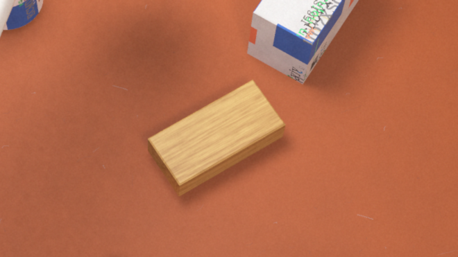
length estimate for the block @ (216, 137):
0.124 m.
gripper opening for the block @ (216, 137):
0.061 m.
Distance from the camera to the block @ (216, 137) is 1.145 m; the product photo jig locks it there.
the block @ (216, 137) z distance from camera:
1.145 m.
